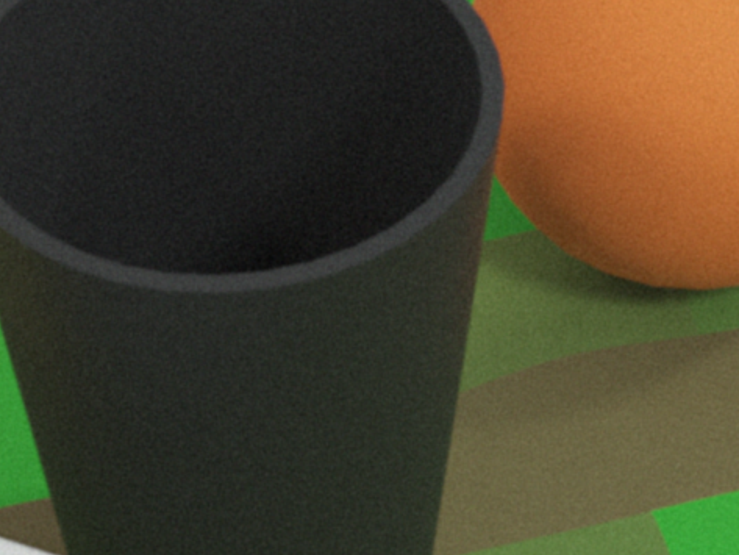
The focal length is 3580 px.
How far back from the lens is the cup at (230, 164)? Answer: About 52.3 cm.
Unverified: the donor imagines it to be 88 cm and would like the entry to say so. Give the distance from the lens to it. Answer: About 52.3 cm.
